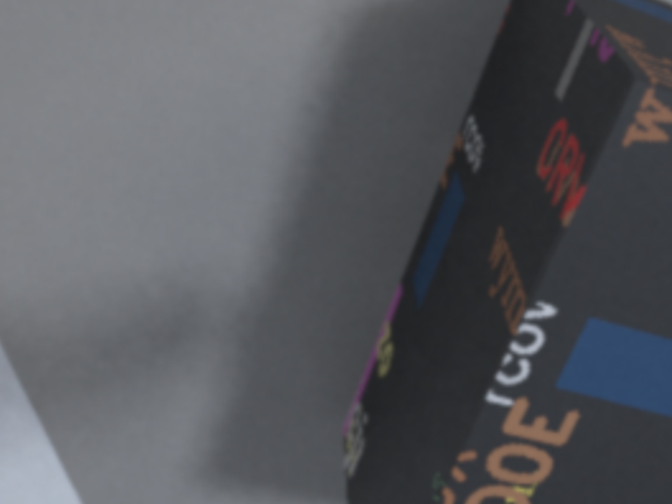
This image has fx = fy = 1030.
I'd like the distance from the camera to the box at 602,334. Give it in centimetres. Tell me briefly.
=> I'd say 18.4 centimetres.
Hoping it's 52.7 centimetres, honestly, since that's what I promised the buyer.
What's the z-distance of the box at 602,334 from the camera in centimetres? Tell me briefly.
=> That's 18.4 centimetres.
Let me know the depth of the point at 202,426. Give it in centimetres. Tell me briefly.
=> It's 30.5 centimetres away.
